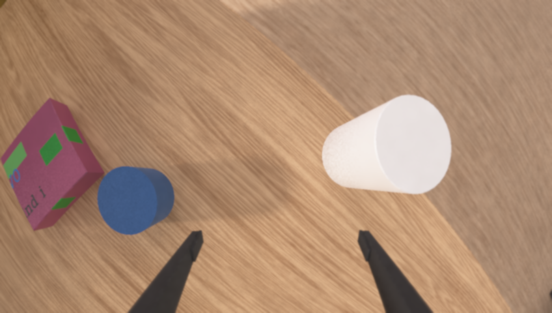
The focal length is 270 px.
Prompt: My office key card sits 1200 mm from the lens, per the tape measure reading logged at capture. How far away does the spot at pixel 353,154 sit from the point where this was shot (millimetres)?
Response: roughly 148 mm

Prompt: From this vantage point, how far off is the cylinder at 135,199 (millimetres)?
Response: roughly 147 mm

